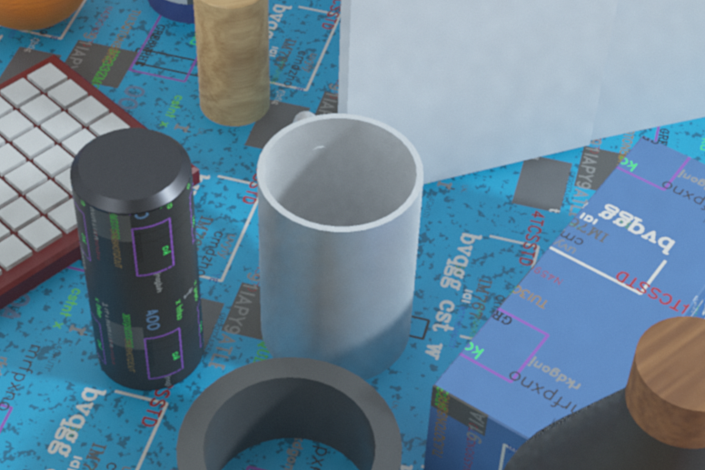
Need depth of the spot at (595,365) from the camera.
About 27.2 inches

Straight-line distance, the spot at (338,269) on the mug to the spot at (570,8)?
About 8 inches

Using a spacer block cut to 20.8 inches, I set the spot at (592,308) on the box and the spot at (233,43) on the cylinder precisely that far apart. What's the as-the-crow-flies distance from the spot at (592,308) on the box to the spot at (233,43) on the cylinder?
20.8 inches

